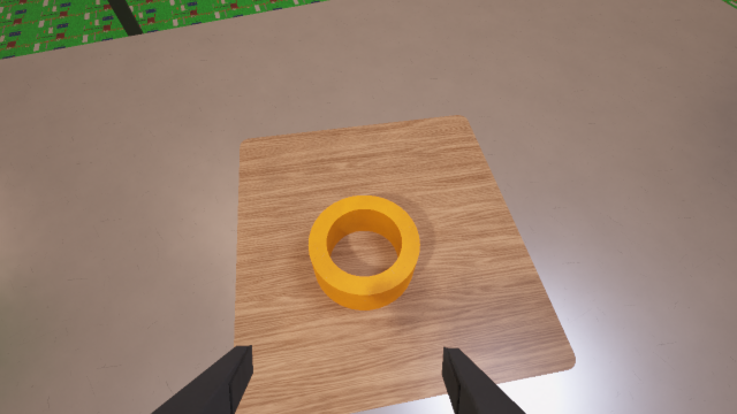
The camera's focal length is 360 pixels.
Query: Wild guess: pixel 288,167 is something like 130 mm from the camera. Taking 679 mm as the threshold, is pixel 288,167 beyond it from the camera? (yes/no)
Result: No
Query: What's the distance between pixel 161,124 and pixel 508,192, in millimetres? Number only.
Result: 486
